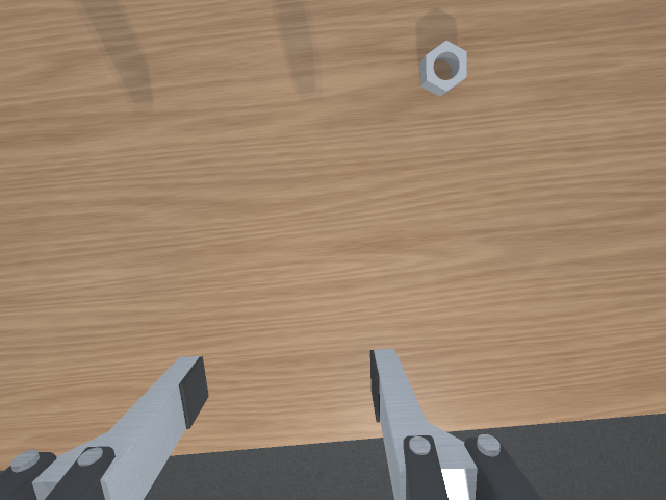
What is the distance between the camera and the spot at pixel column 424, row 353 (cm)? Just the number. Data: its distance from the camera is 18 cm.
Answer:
18
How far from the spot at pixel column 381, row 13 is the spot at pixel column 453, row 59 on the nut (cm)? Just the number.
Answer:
3.9
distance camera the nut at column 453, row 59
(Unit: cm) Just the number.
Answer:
14.6
